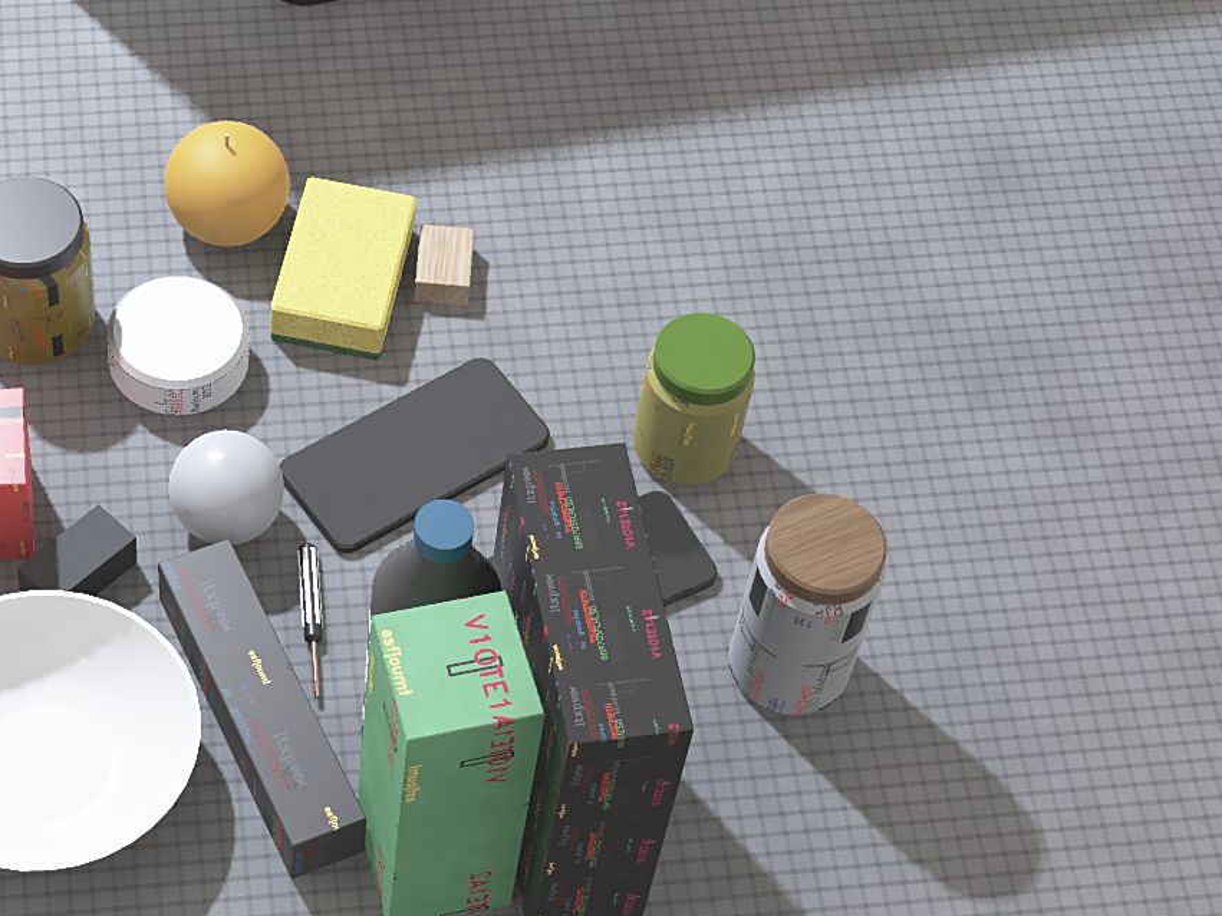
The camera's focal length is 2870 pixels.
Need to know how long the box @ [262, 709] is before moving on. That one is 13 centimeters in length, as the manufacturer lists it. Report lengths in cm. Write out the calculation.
Actual span ≈ 13.0 cm (given)
There's nothing to calculate: the length is 13.0 cm.
